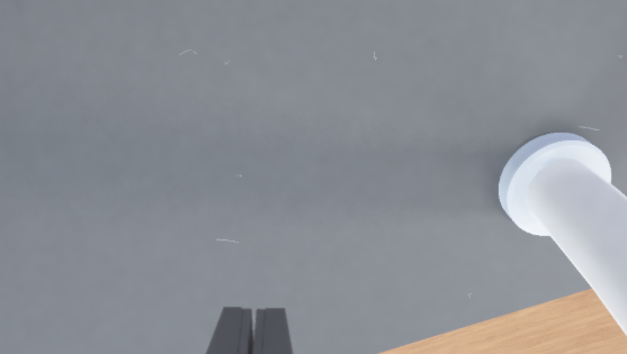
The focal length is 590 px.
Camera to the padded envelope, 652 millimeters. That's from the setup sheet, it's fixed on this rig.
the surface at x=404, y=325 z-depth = 566 millimeters
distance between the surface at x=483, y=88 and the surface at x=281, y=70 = 160 millimeters
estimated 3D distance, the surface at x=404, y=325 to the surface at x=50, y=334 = 321 millimeters
